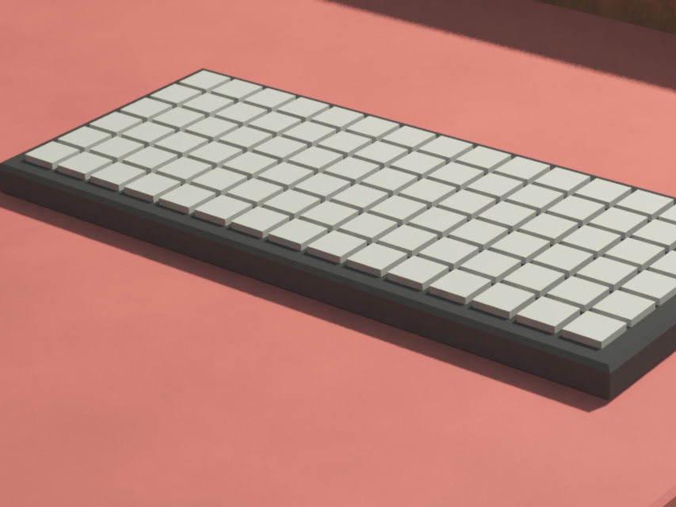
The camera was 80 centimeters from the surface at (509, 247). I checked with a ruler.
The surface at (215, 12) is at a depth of 108.8 centimeters.
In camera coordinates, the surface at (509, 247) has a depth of 80 centimeters.
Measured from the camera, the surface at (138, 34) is 106.4 centimeters away.
